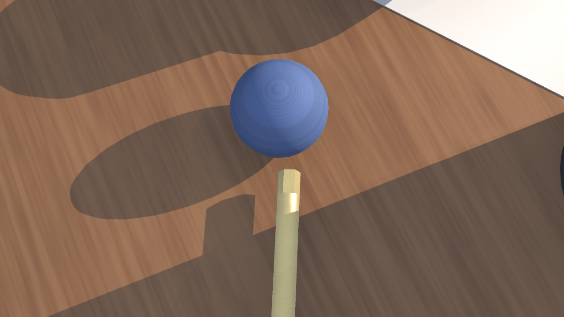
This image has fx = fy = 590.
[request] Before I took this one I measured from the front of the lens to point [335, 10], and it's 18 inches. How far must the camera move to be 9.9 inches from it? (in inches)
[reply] 8.1 inches
